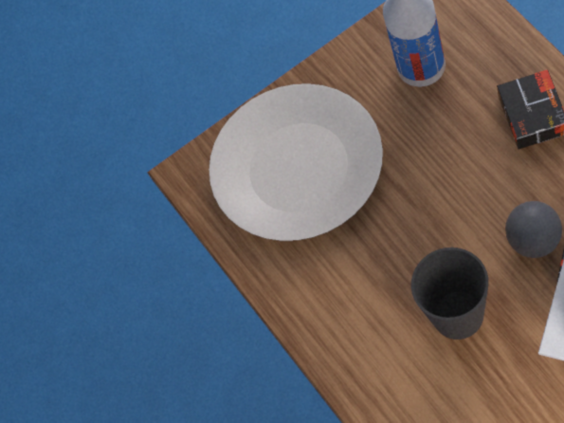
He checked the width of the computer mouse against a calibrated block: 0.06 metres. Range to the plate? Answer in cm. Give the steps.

Real size ≈ 21.6 cm
Endpoints: (235, 222), (356, 101)
Apparent size = √((356 - 235)² + (222 - 101)²) = 171 px
Focal length ≈ 1390 px
Distance from the camera = focal length × real size / apparent size = 1390 × 21.6 / 171 = 175.6 cm
